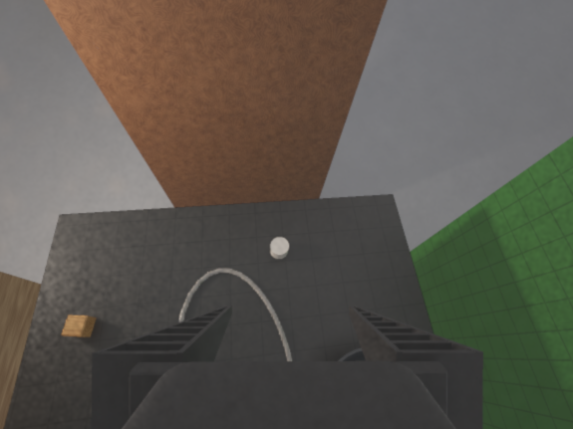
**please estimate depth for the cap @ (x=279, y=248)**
The depth is 16.7 inches.

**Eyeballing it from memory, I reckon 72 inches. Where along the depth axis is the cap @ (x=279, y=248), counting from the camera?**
It's 16.7 inches away.

